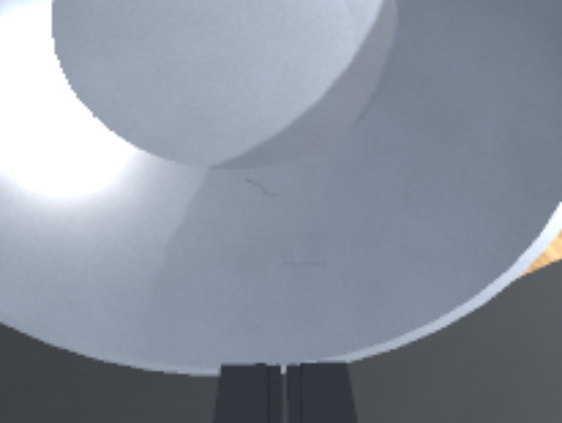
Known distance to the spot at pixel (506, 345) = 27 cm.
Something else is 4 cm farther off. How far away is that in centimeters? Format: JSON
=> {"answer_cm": 31}
